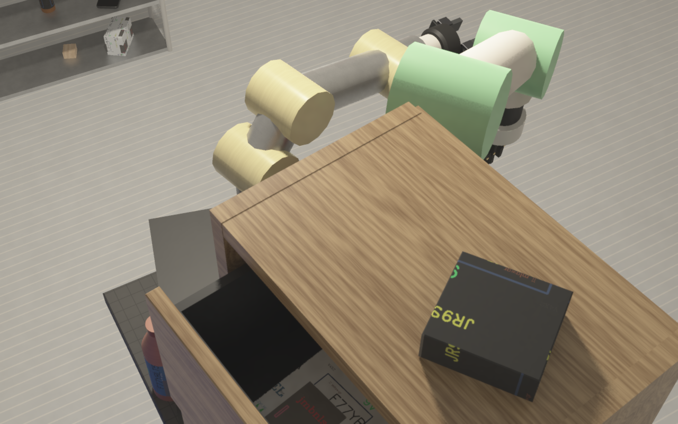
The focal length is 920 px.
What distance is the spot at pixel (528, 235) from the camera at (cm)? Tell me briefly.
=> It's roughly 66.2 cm from the lens.
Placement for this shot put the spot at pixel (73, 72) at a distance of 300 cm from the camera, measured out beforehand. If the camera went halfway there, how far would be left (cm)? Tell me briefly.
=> That would be 150 cm.
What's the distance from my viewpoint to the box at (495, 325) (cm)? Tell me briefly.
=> The camera is 57.3 cm from the box at (495, 325).
